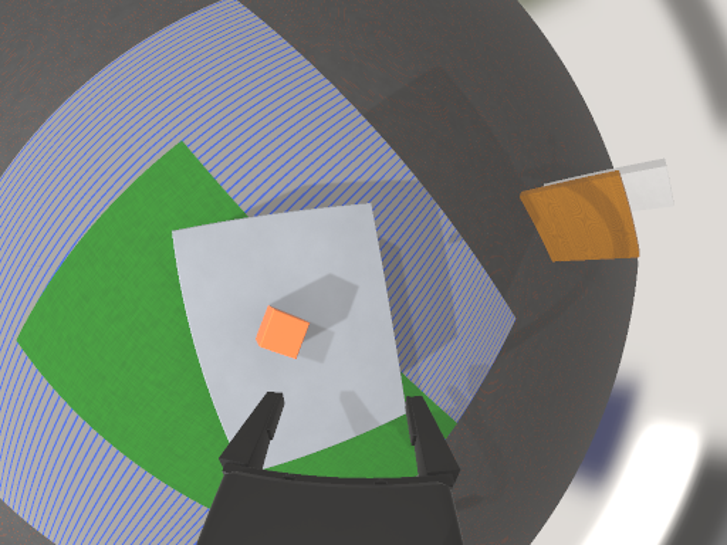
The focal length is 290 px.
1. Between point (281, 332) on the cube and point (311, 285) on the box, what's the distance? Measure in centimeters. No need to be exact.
About 5 centimeters.
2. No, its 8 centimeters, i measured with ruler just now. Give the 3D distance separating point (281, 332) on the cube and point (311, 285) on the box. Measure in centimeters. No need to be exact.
8 centimeters.
